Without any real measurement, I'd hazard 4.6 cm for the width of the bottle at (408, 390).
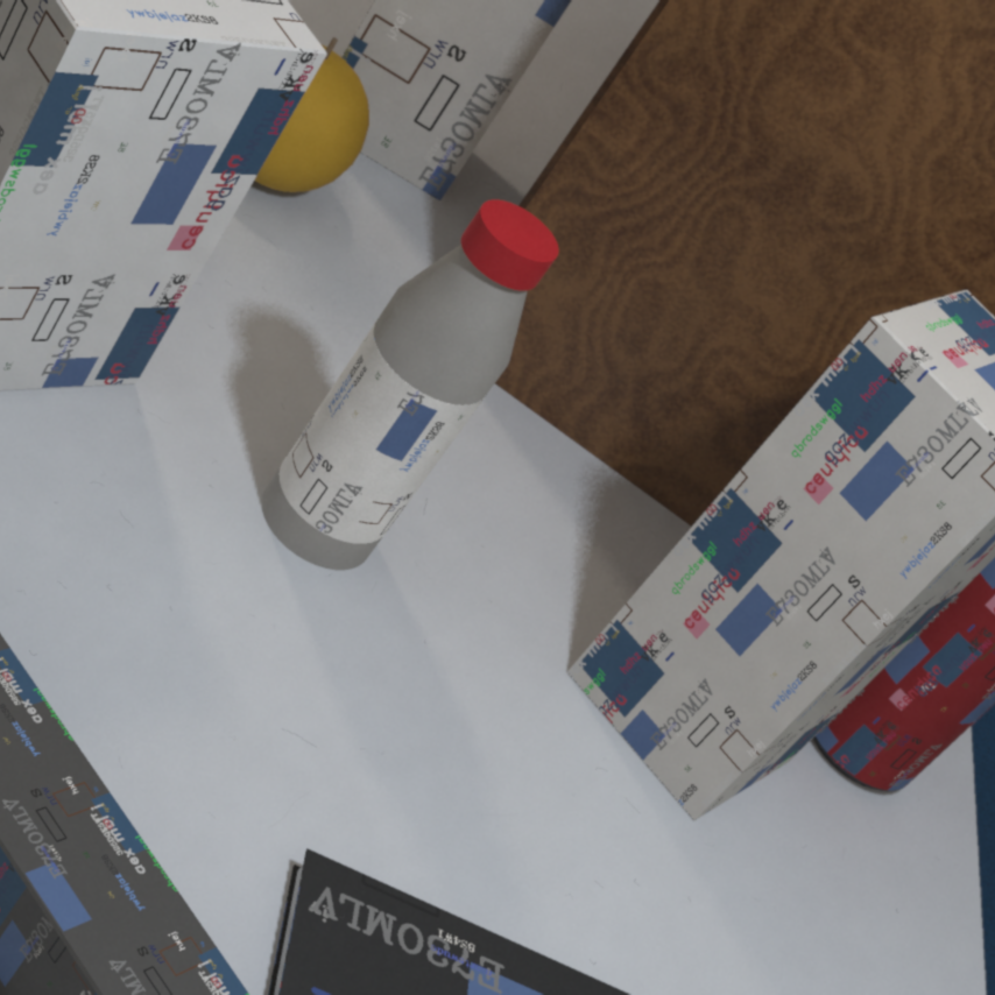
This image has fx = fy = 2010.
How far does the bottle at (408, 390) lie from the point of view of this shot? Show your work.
Real size ≈ 4.4 cm
Opposite edges: (359, 347), (466, 420)
Size in the image = sqrt((466 - 359)^2 + (420 - 347)^2) = 130 px
Depth = focal length * real size / size in the image = 2010 * 4.4 / 130 = 68.0 cm
